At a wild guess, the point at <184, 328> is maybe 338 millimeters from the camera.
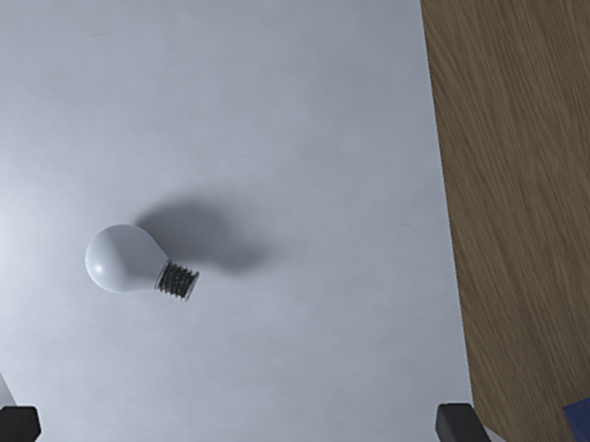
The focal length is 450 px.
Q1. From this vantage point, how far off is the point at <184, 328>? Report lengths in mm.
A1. 388

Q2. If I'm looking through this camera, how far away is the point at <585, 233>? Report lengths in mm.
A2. 1277

